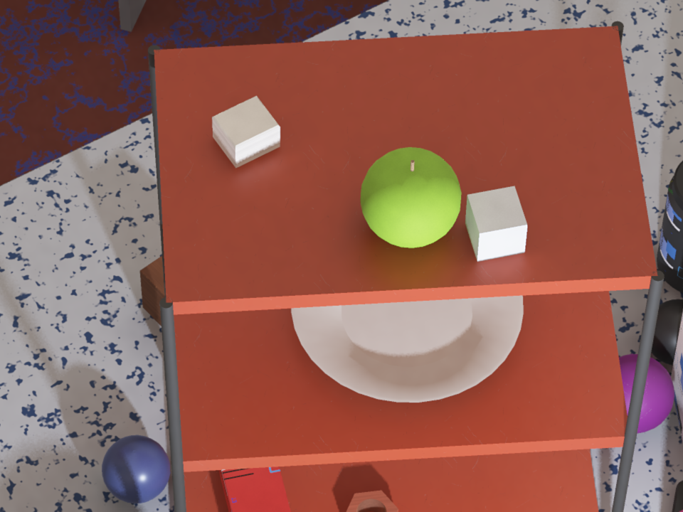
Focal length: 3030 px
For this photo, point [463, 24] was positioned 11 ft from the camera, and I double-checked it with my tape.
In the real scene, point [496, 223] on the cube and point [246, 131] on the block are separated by 0.8 ft, point to point.
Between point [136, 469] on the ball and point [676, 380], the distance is 1.8 ft.
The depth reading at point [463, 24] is 11 ft.
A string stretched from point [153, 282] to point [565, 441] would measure 1.8 ft.
